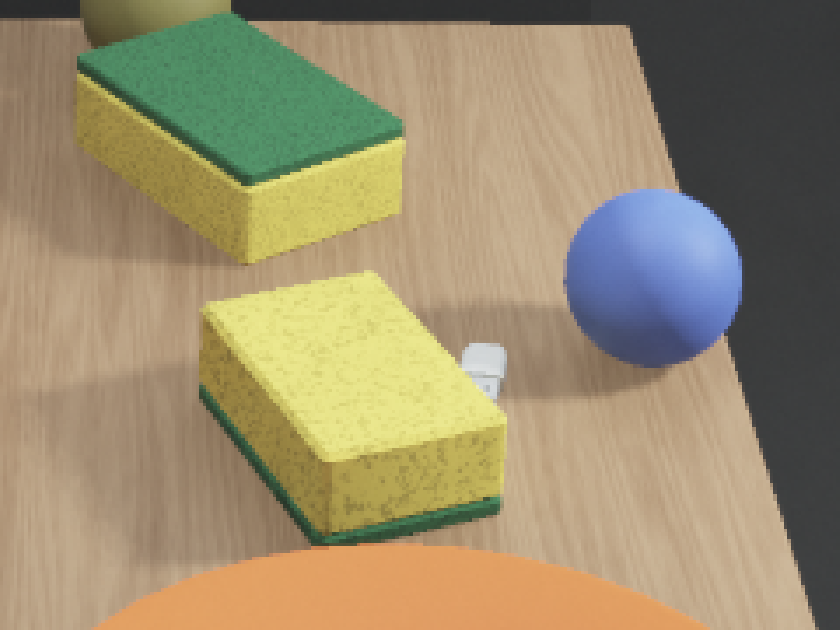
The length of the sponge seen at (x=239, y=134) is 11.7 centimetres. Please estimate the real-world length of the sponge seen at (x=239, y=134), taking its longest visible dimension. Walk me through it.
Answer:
True span = 11.7 cm (your figure)
So the length is 11.7 cm.
